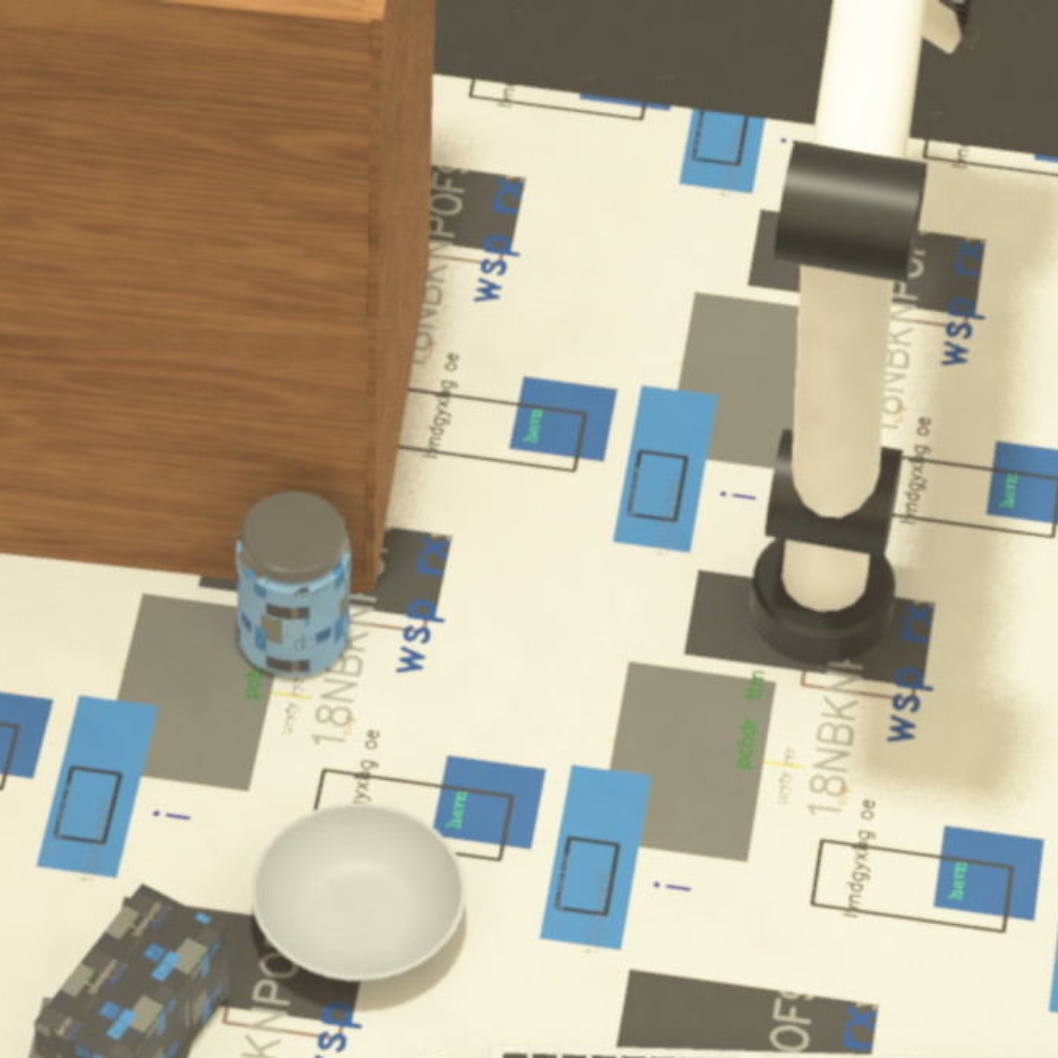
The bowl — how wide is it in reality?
0.14 metres
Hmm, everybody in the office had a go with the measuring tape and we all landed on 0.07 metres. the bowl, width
0.07 metres
